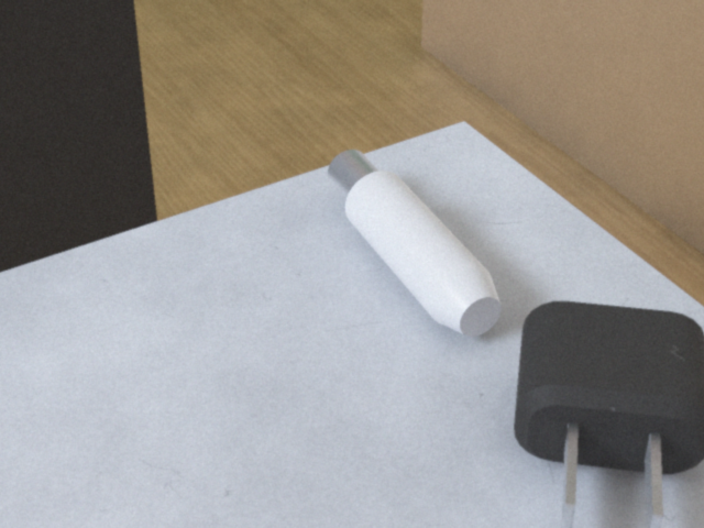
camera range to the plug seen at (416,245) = 0.246 m
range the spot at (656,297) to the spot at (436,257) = 0.045 m
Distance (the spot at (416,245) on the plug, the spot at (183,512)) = 0.069 m
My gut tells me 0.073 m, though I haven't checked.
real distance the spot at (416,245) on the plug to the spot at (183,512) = 0.069 m
